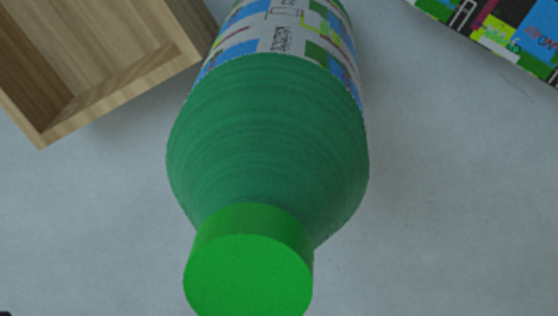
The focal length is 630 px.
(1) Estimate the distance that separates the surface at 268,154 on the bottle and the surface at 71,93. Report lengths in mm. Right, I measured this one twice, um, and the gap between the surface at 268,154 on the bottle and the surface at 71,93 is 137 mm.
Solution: 137 millimetres
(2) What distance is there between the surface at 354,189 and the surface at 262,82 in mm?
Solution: Around 29 millimetres
